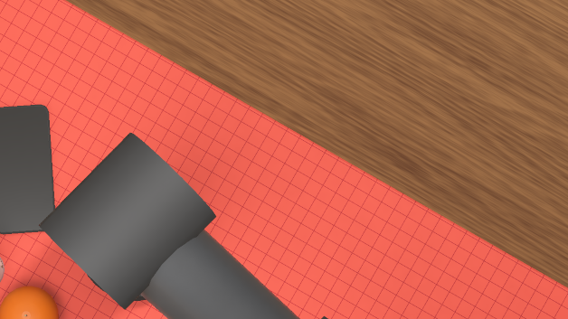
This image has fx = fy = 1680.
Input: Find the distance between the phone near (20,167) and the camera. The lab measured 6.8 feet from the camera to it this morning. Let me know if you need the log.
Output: 6.8 feet
